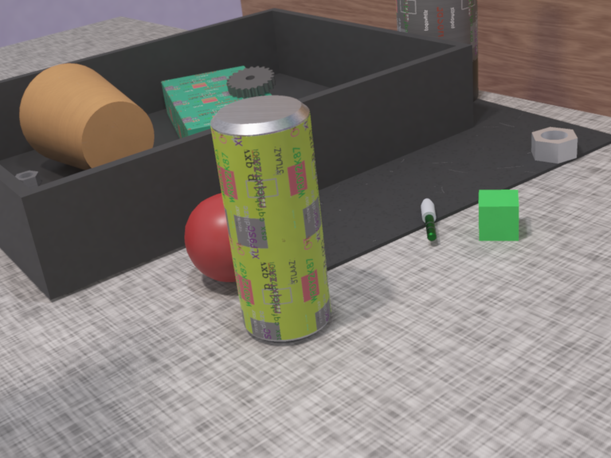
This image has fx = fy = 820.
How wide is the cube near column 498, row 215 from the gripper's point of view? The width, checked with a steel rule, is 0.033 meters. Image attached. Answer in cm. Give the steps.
Actual span = 3.3 cm (your figure)
No estimate is needed, so the answer is 3.3 cm.
